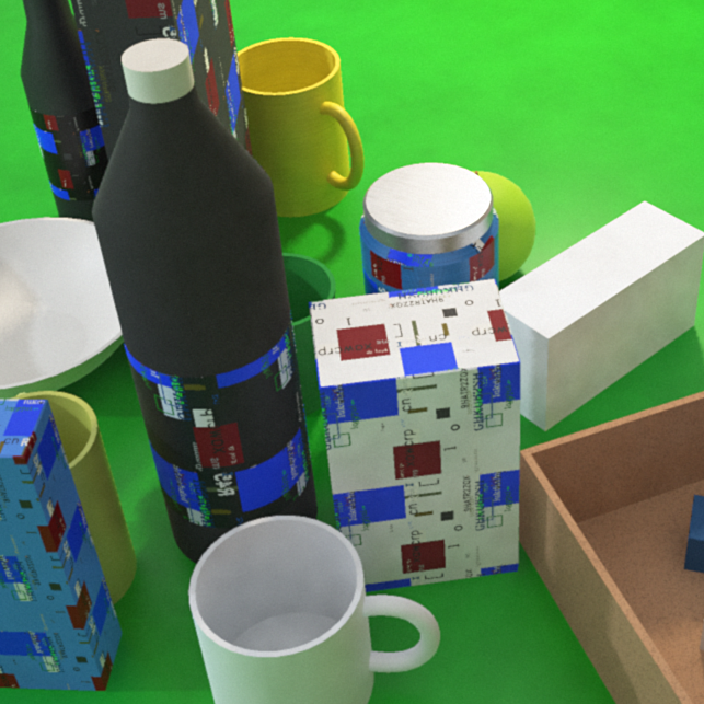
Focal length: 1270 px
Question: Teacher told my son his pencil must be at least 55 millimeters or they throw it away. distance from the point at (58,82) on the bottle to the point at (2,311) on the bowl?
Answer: 170 millimeters

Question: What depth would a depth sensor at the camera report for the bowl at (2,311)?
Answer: 928 millimeters

